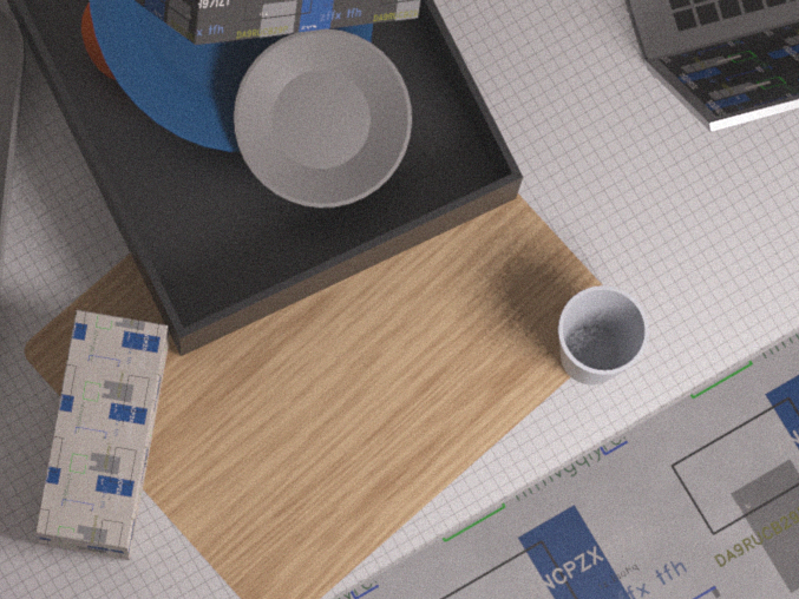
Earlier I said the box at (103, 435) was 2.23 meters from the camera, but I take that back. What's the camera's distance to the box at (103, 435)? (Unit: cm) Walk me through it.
Physical size ~ 18.5 cm
Edge pixels: (81, 551), (123, 319)
Apparent size = sqrt((123 - 81)**2 + (551 - 319)**2) = 236 px
Focal length ~ 3730 px
Distance from the camera = focal length * physical size / apparent size = 3730 * 18.5 / 236 = 292.4 cm
